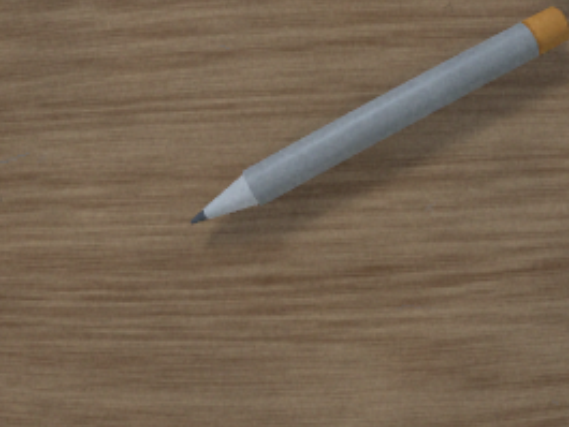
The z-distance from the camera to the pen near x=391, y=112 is 166 mm.
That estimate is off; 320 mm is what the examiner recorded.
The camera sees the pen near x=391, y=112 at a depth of 320 mm.
